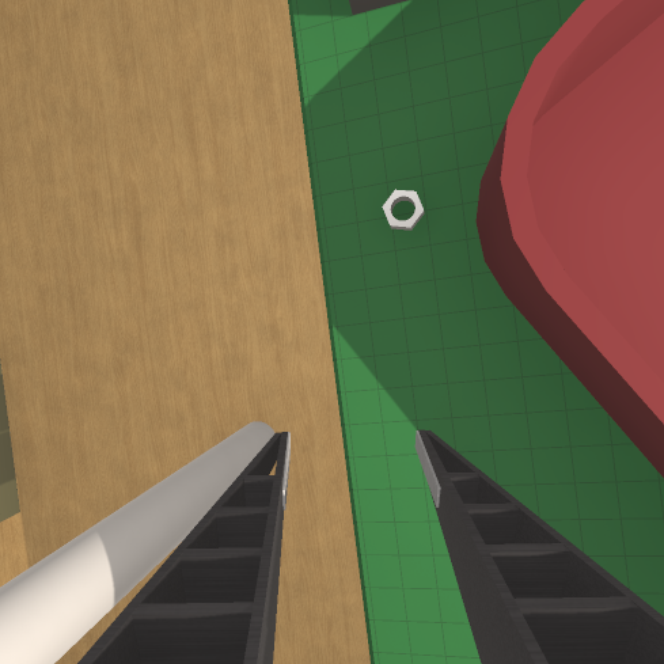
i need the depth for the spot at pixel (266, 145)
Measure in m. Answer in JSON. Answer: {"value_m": 0.996}
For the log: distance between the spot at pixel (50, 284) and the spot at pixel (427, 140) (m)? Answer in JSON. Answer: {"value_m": 1.232}
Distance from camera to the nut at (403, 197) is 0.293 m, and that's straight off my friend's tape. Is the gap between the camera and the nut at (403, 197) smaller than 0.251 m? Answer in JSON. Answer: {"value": false}
